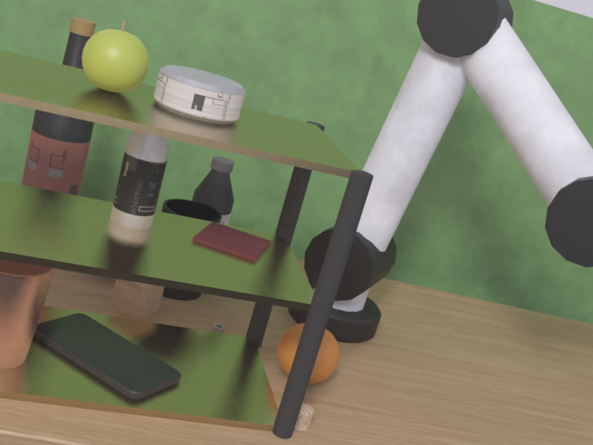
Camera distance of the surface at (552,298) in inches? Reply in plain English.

Somewhere near 61.5 inches.

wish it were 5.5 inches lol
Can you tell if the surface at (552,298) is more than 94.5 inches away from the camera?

No.

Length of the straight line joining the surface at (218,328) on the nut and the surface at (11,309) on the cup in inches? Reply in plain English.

Just about 11.8 inches.

